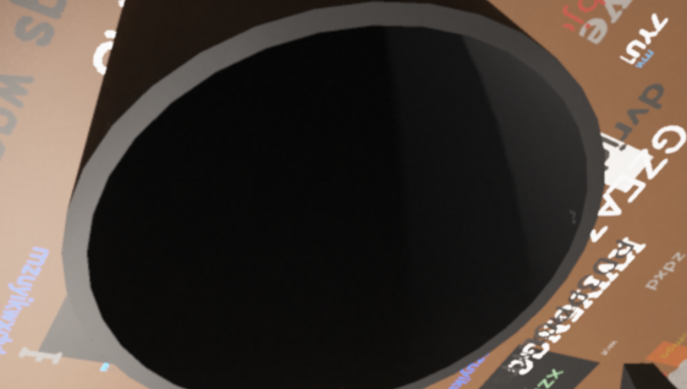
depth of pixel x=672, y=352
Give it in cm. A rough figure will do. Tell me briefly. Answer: Roughly 37 cm from the viewpoint.
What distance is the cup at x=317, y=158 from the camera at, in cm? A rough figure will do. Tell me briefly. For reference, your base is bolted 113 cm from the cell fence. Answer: Maybe 18 cm.
